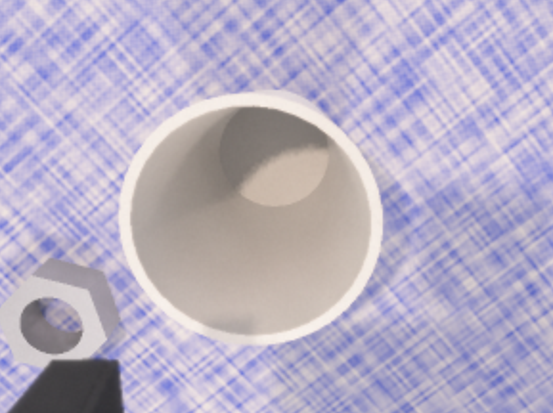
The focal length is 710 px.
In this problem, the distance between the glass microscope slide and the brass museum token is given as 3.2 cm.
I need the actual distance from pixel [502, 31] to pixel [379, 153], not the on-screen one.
Approximately 6.5 cm.
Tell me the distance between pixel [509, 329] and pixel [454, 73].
Just about 11.3 cm.
